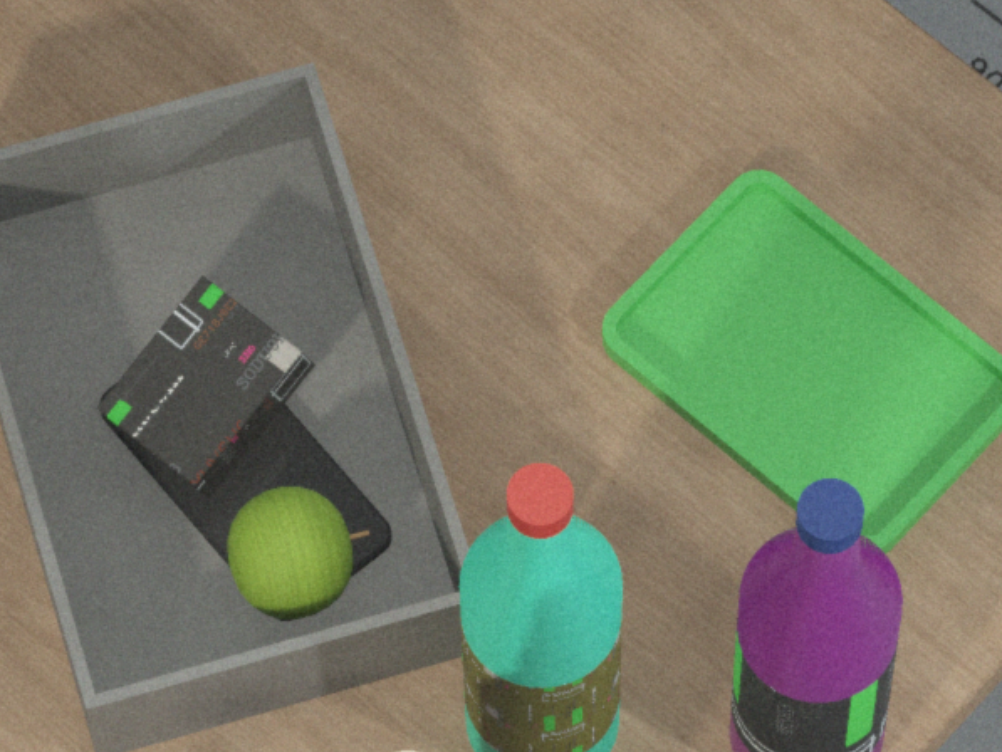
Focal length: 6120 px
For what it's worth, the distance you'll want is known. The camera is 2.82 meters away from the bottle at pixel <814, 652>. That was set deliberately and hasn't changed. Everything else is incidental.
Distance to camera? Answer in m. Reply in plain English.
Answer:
The distance from the camera to the bottle at pixel <814, 652> is 2.82 meters.
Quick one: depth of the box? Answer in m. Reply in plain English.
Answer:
The depth of the box is 3.04 meters.
